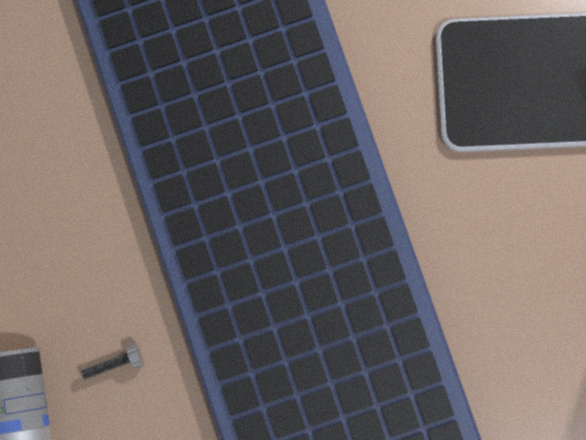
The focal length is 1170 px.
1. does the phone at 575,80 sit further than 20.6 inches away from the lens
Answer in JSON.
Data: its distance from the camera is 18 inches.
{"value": false}
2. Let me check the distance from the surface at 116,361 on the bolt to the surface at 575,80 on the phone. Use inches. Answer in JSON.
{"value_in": 8.2}
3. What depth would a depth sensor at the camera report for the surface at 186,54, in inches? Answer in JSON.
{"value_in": 18}
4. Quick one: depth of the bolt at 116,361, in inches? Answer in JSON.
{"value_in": 17.7}
